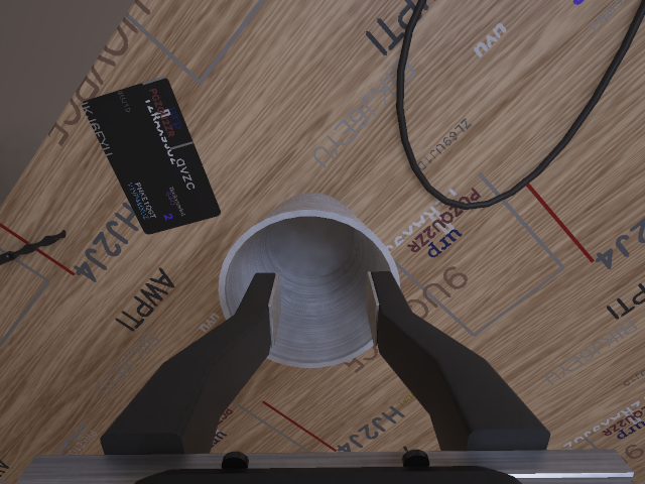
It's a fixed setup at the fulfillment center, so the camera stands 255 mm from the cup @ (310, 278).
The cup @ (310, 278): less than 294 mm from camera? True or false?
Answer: true
